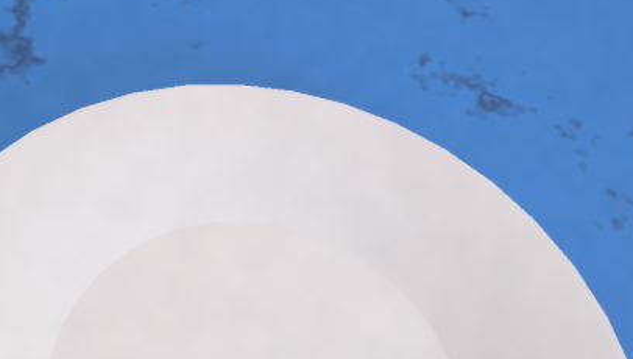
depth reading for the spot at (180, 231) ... 255 millimetres.
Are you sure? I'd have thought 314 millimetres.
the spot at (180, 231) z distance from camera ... 255 millimetres.
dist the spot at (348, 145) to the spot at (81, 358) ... 111 millimetres.
